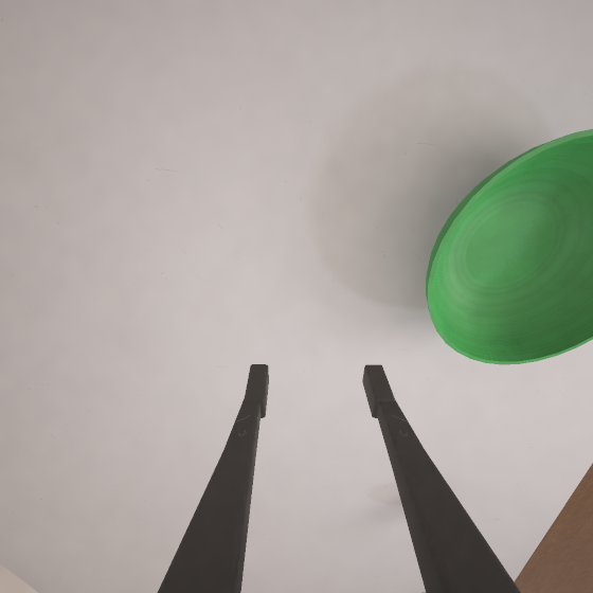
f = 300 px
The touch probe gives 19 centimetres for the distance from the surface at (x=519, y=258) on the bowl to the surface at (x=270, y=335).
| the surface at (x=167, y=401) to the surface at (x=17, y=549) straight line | 36 centimetres |
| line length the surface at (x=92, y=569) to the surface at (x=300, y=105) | 63.1 centimetres |
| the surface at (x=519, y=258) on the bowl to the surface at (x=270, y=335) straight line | 19 centimetres |
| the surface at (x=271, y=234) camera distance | 19.8 centimetres |
